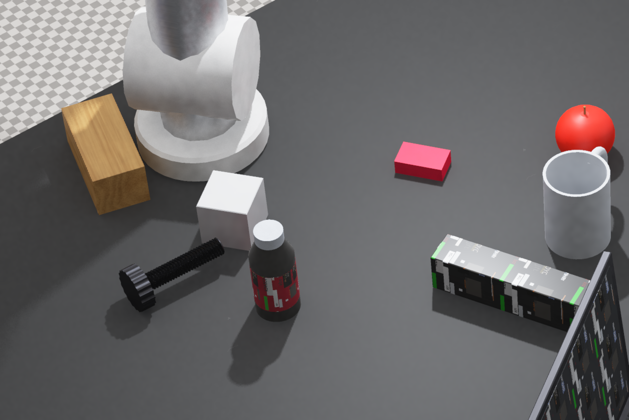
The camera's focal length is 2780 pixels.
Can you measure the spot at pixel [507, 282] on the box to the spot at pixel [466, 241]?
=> Roughly 7 cm.
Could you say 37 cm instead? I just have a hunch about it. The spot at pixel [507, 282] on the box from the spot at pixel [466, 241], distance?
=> Roughly 7 cm.
